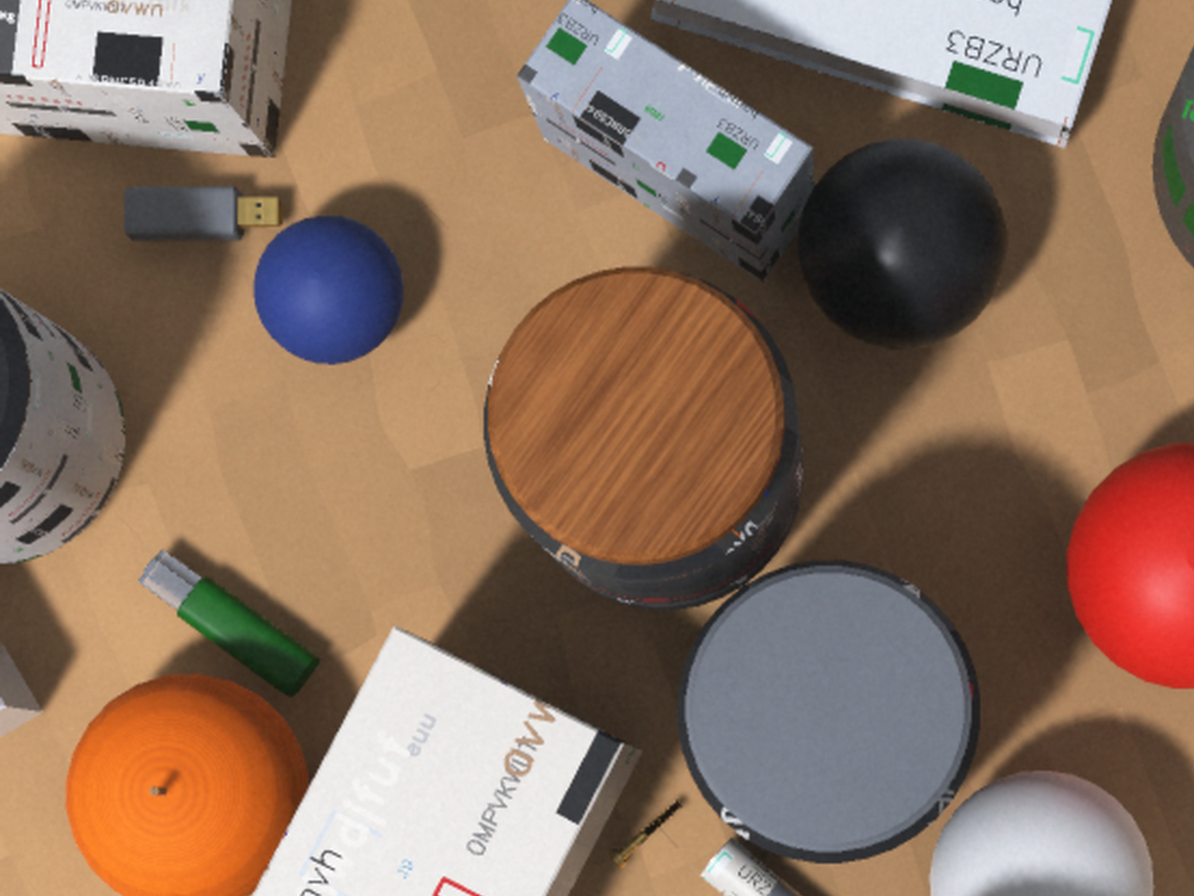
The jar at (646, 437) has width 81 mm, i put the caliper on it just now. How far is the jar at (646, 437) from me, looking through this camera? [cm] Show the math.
Physical size = 8.1 cm (your figure)
Edge pixels: (484, 439), (799, 439)
Apparent size = 799 - 484 = 315 px
Focal length ≈ 2910 px
Distance = focal length · physical size / apparent size = 2910 · 8.1 / 315 = 74.8 cm
